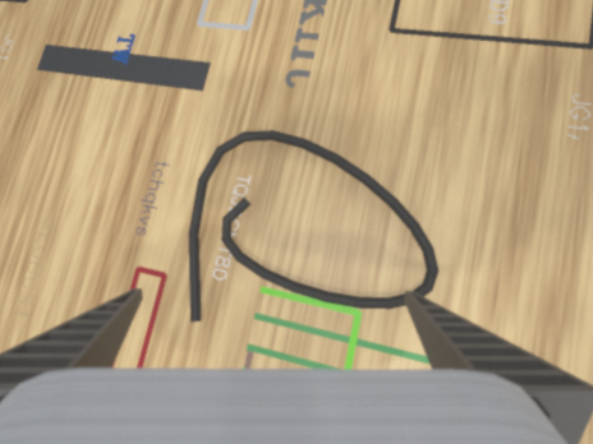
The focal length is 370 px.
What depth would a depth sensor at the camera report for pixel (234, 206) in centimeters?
22.4 centimetres
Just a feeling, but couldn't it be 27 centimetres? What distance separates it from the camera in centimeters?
22.4 centimetres
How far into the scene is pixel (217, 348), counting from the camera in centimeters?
21.1 centimetres
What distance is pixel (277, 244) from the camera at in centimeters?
21.6 centimetres
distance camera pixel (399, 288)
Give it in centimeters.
20.3 centimetres
